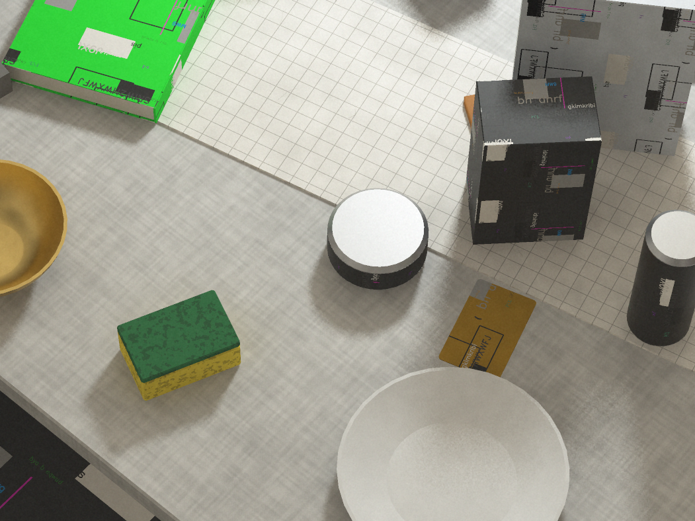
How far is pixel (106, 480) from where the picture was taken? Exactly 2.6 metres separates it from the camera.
2.6 metres.

